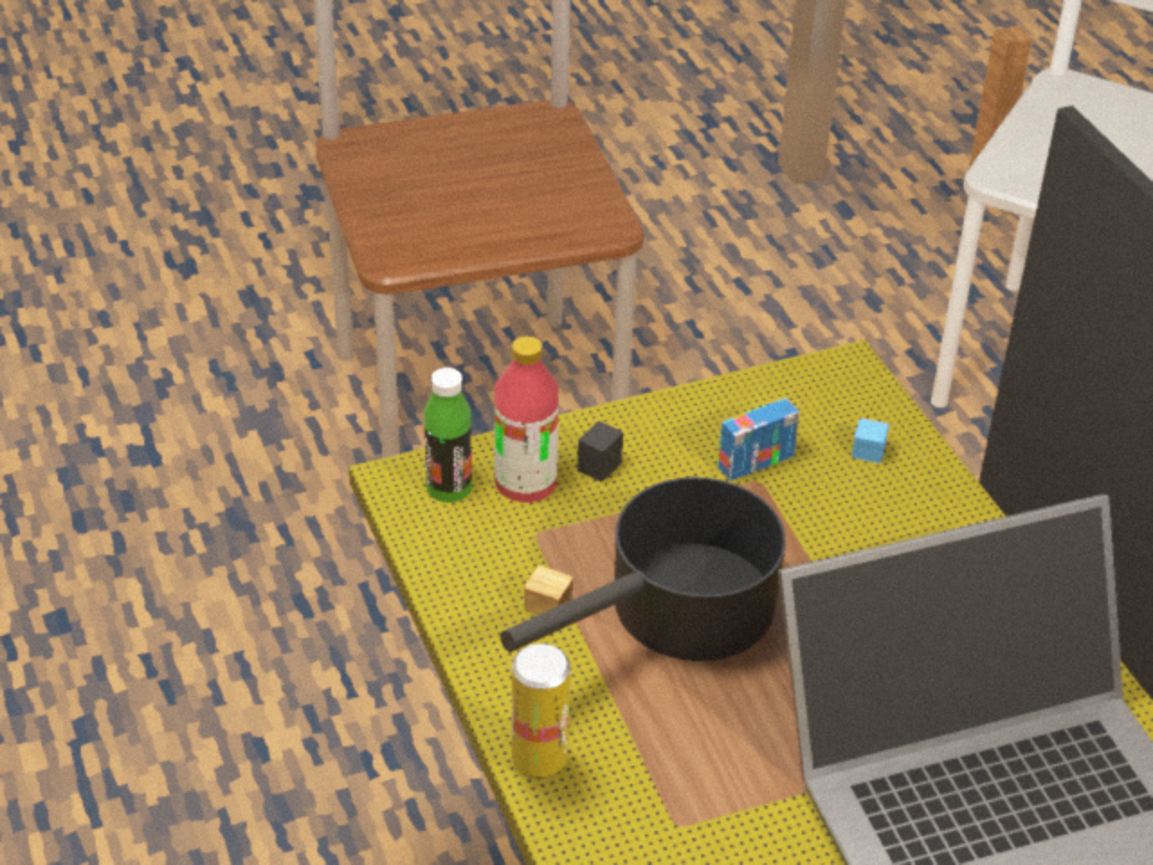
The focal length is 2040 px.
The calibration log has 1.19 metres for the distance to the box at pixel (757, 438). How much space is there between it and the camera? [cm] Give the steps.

Distance = 119.0 cm (your figure)
No estimate is needed, so the answer is 119.0 cm.
